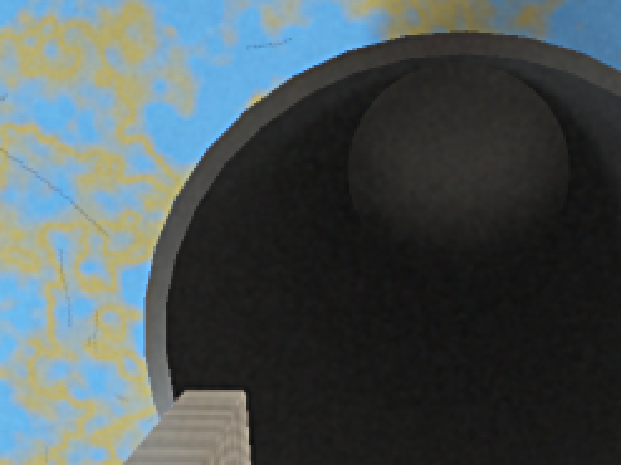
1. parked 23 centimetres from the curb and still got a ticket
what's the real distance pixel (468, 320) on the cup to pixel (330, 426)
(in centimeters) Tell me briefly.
My estimate is 6 cm.
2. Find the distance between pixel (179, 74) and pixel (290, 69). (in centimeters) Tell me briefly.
The distance is about 2.8 cm.
